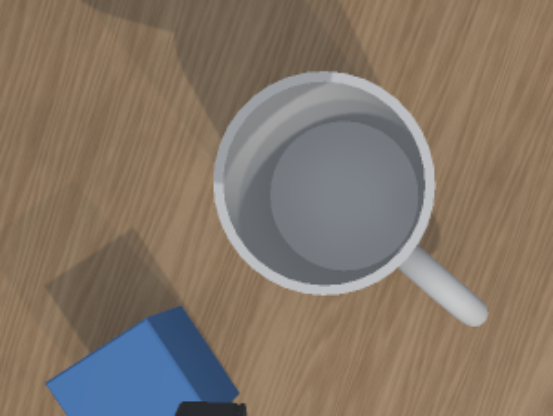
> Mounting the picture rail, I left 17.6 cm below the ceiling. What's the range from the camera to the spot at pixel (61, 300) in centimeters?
32.2 cm
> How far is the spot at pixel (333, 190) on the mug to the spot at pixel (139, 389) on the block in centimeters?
10.8 cm
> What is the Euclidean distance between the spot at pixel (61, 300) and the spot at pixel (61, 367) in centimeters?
2.9 cm
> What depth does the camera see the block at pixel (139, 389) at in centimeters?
26.9 cm
